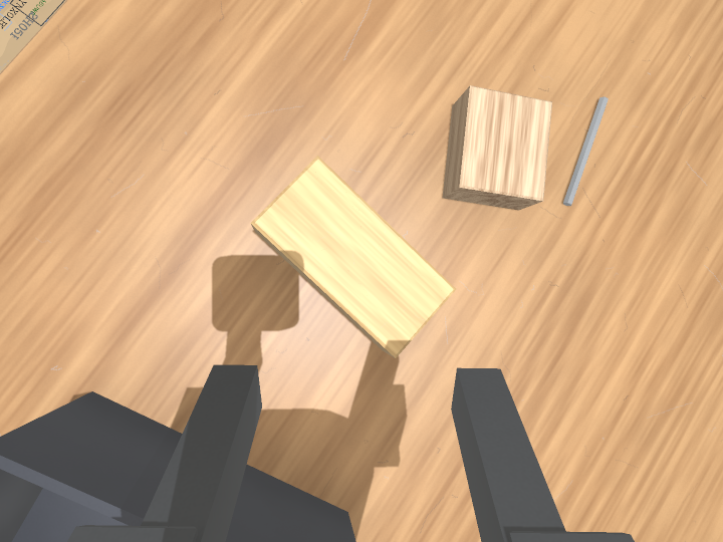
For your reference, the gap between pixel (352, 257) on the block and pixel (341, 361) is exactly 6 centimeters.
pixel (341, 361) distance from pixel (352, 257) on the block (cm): 6
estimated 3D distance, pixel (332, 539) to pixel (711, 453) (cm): 22.6
